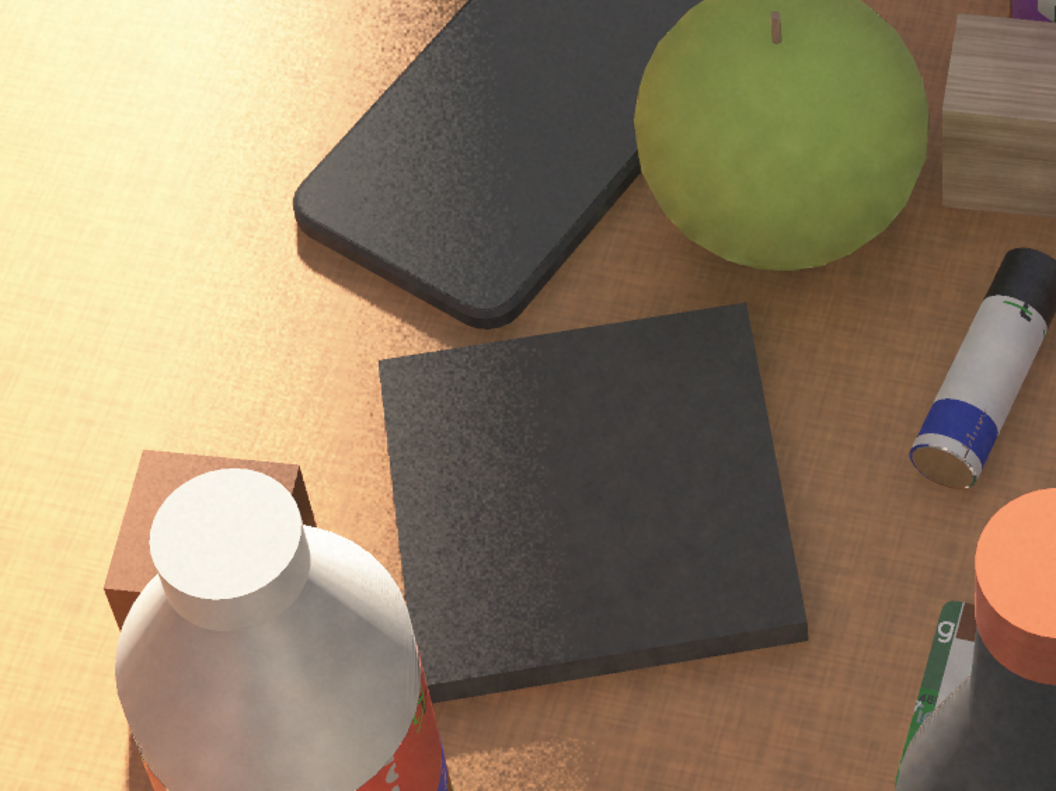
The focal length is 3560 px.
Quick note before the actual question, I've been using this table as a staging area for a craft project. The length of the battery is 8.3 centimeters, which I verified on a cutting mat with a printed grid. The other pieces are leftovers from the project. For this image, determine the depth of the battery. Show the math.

True size = 8.3 cm, as given
Opposite edges: (935, 482), (1045, 254)
Apparent size = √((1045 - 935)² + (482 - 254)²) = 253 px
Depth = focal length · true size / apparent size = 3560 · 8.3 / 253 = 116.8 cm
